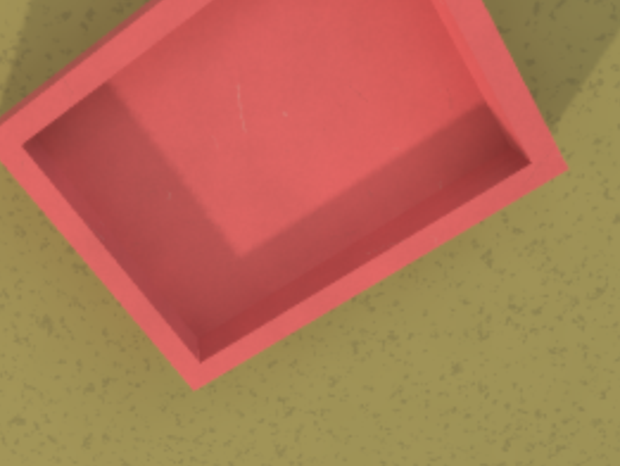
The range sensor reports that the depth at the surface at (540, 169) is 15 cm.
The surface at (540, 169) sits 15 cm from the camera.
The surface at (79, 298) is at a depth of 15.8 cm.
